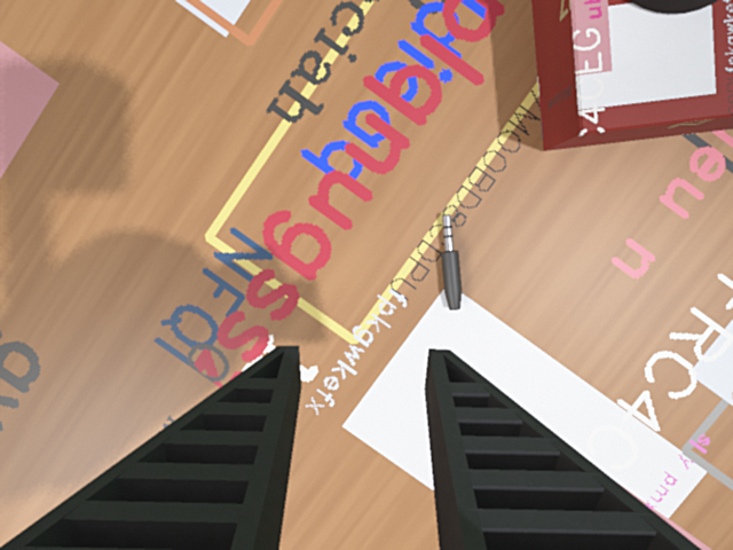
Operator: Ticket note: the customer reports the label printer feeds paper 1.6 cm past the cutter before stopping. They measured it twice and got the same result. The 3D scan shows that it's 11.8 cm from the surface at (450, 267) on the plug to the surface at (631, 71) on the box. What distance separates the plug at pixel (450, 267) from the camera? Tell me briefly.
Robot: 27 cm.
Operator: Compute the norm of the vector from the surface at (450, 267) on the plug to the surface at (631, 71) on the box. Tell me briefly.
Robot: 11.8 cm
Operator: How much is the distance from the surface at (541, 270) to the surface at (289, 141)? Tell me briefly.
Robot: I get 15.2 cm.
